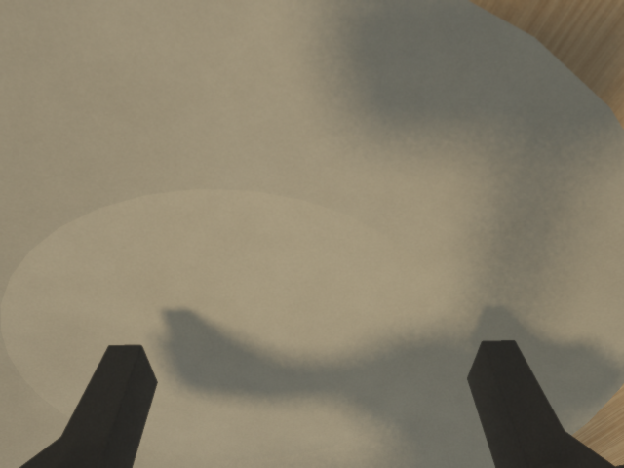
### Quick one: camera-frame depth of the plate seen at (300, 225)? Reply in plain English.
Depth: 11.2 cm.

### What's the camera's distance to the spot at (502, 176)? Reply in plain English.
Somewhere near 9.4 cm.

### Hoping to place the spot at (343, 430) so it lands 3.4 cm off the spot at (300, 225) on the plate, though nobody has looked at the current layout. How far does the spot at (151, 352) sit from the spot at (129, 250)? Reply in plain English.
Close to 4.5 cm.

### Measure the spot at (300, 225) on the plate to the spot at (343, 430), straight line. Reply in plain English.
roughly 11.1 cm

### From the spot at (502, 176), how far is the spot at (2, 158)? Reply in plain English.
Roughly 10.5 cm.

